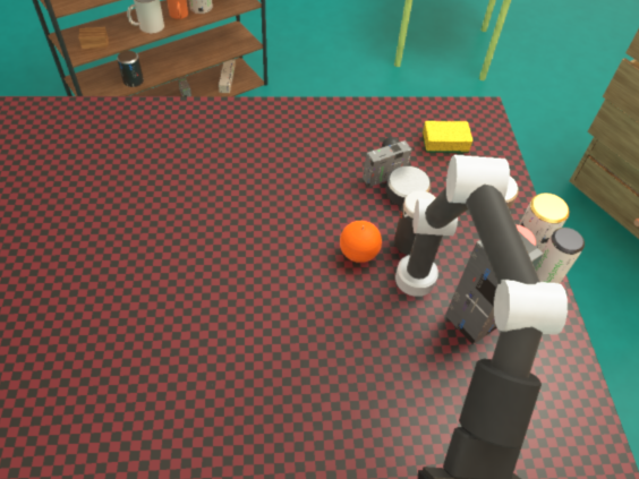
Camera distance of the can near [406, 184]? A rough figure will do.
114 centimetres.
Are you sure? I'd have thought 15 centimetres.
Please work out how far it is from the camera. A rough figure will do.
114 centimetres from the camera.
